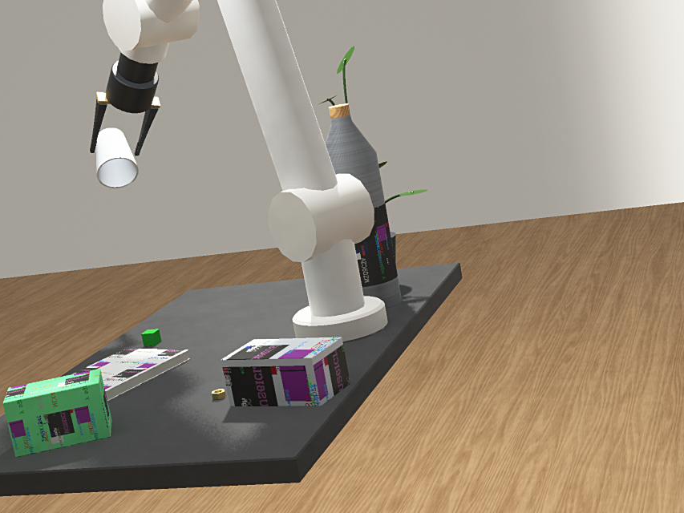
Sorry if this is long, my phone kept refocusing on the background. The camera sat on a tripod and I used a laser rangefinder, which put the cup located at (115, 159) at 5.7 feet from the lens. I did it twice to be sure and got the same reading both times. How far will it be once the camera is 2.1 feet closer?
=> 3.6 feet
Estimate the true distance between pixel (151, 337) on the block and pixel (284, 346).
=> 1.1 feet
